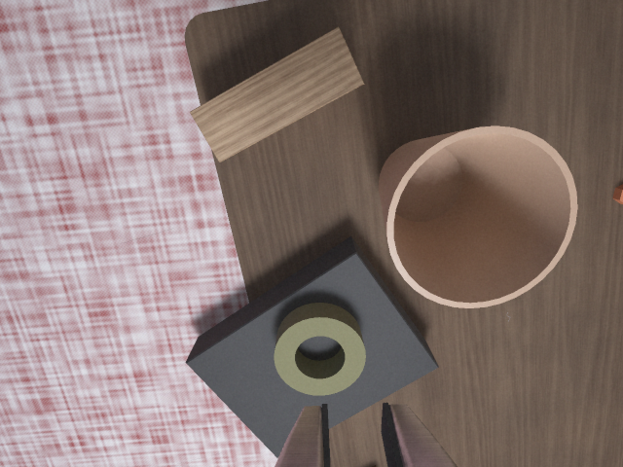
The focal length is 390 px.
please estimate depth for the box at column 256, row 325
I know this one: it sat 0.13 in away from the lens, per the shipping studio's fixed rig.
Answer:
0.13 in can't be right. It looks like about 10.3 in.
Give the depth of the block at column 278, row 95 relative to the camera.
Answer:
8.2 in.
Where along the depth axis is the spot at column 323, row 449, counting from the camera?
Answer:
3.6 in.
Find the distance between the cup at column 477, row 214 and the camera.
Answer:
9.4 in.
